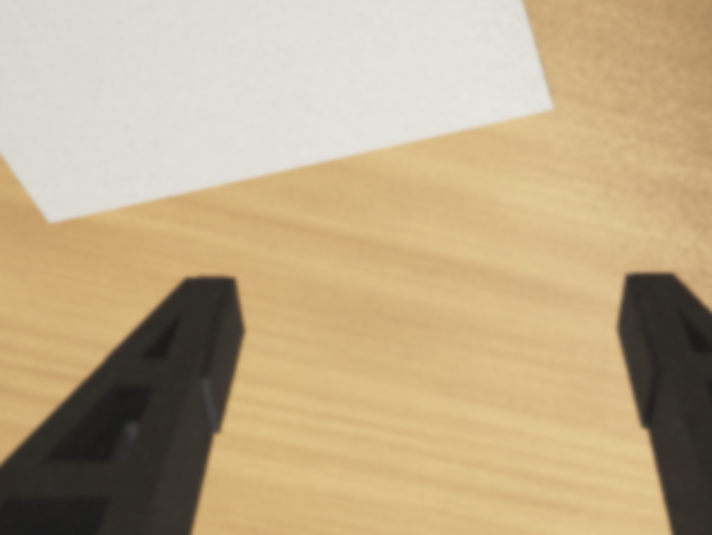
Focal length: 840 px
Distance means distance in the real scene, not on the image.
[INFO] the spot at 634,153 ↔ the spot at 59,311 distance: 5.4 in
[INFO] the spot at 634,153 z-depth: 6.1 in
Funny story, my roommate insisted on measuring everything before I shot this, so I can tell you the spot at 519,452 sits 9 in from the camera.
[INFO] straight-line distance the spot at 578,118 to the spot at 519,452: 4.1 in
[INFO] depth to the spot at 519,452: 9 in
